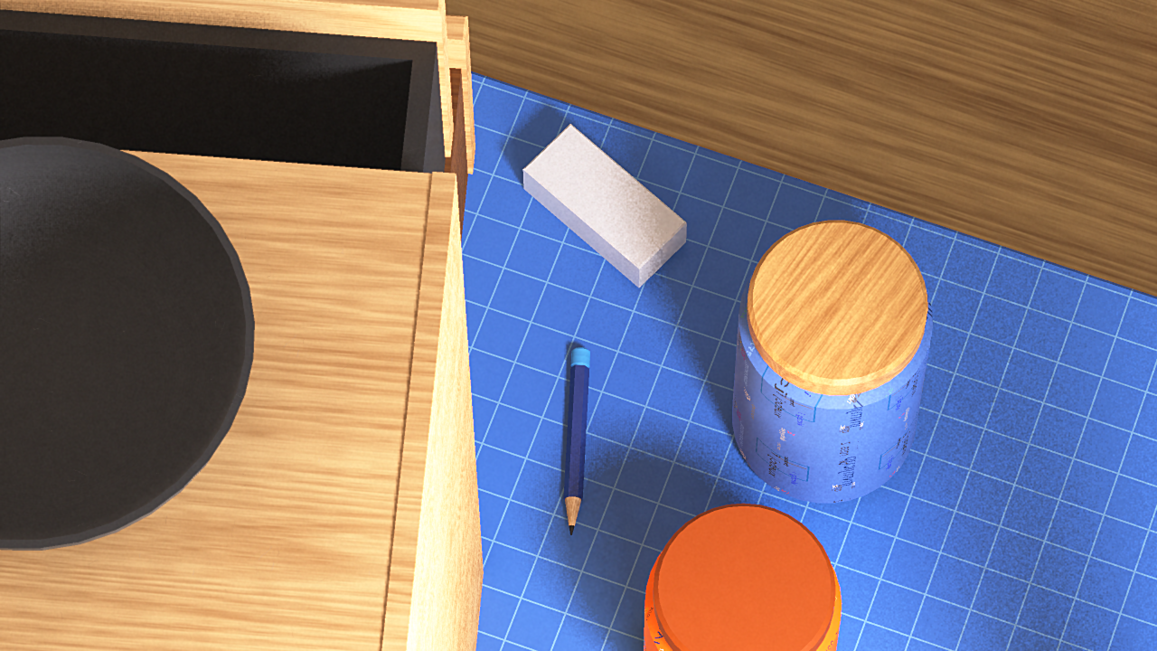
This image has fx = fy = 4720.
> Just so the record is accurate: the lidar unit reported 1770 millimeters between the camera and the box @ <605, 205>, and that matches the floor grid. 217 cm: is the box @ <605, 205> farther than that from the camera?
no
